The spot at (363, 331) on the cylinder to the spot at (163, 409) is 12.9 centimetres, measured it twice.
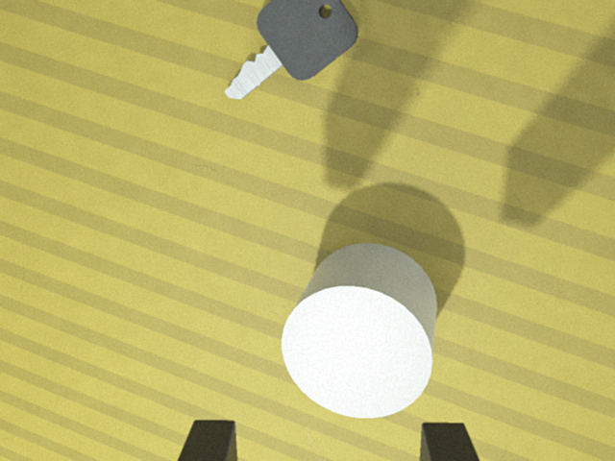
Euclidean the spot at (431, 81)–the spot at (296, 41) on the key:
4.6 centimetres
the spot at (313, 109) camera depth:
19.7 centimetres
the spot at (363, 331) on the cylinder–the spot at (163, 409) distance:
12.9 centimetres
